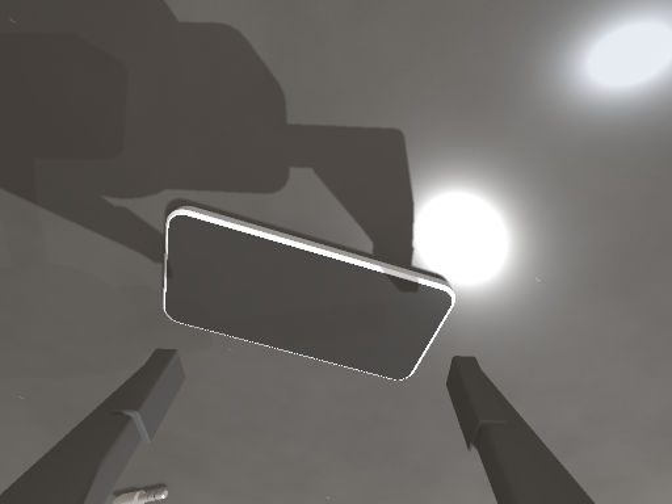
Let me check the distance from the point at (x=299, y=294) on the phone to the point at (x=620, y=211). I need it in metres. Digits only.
0.152
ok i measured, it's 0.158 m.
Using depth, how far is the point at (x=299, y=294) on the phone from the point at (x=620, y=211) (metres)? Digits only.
0.158
